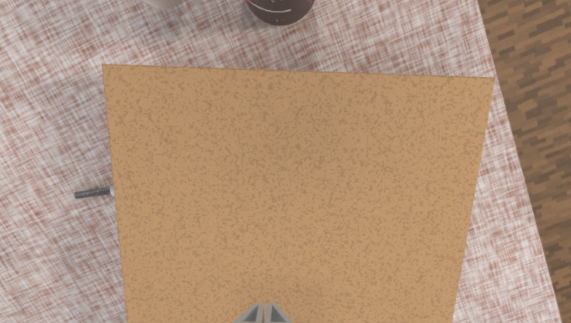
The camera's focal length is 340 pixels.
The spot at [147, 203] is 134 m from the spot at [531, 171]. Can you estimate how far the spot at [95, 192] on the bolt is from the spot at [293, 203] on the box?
about 17.2 centimetres

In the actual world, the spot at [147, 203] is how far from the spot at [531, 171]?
It looks closer to 134 centimetres, so I'd double-check that 134 m.

